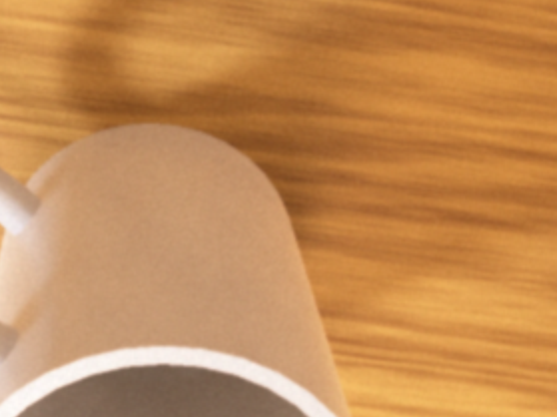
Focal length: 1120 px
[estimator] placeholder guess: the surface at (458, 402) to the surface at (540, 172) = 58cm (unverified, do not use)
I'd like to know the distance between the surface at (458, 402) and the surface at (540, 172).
approximately 6.8cm
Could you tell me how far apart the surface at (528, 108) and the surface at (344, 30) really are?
approximately 5cm
